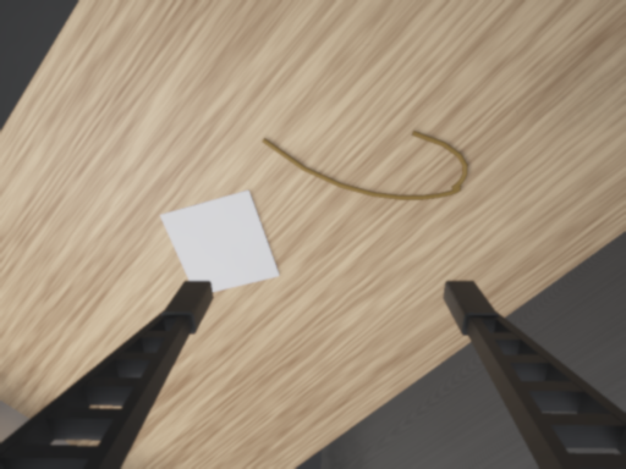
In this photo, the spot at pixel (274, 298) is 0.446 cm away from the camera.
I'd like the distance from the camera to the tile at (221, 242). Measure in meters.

About 0.421 m.

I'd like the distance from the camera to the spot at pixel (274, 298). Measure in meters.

I think there's been a mix-up: it looks like 0.446 m, not 0.446 cm.

